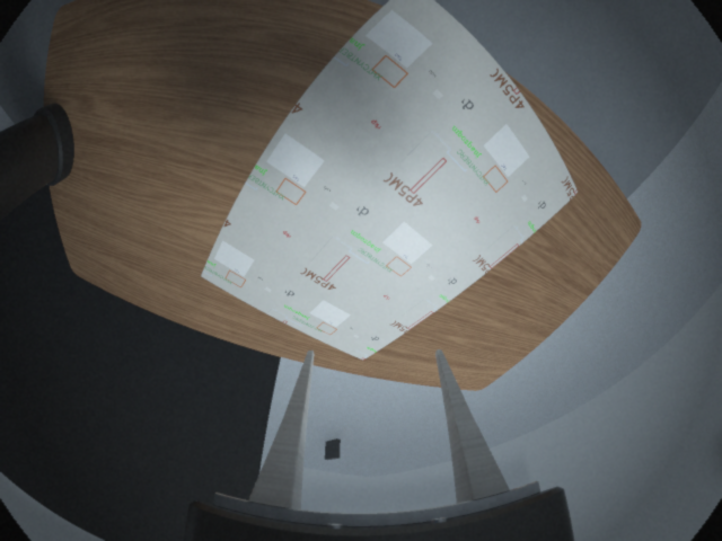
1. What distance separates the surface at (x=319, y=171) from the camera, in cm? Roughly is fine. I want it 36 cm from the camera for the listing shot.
17 cm from the camera.
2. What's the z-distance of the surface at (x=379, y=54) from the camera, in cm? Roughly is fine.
Maybe 12 cm.
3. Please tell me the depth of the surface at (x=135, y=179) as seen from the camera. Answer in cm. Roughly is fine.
16 cm from the camera.
